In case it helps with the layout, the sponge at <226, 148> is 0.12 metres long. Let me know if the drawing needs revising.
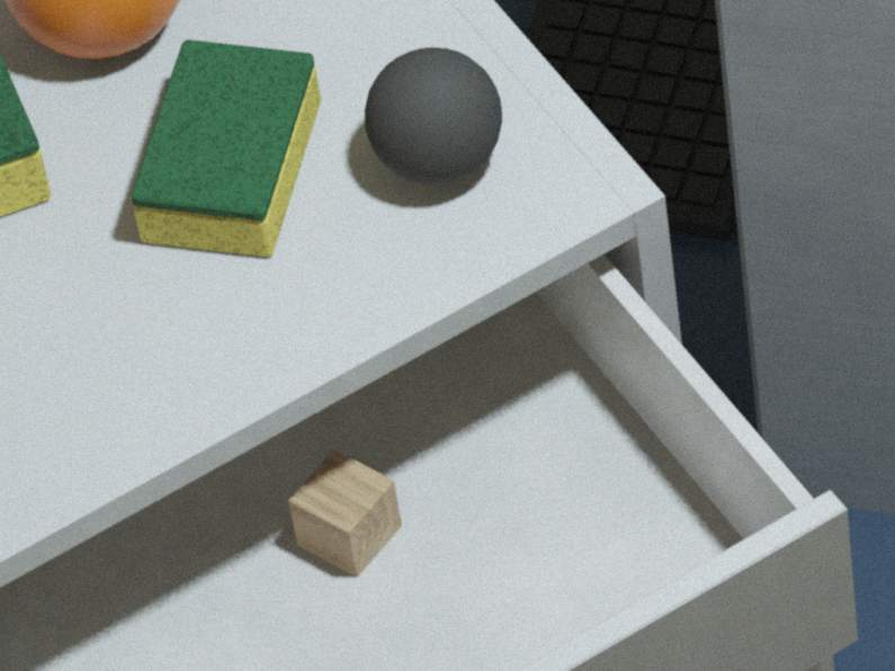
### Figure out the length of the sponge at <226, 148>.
0.12 metres

